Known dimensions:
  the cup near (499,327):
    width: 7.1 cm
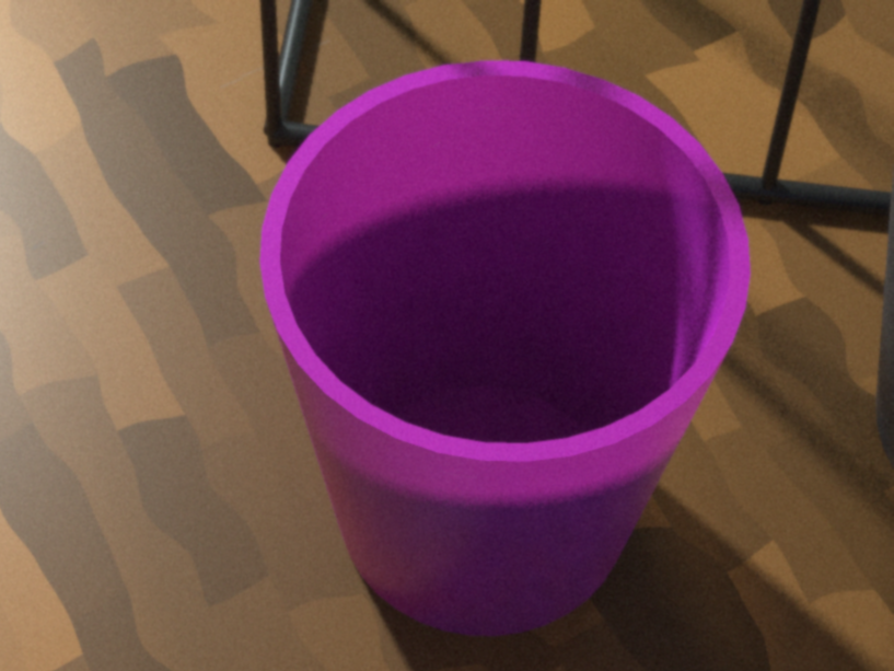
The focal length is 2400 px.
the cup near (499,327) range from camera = 42.4 cm
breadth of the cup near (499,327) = 7.1 cm
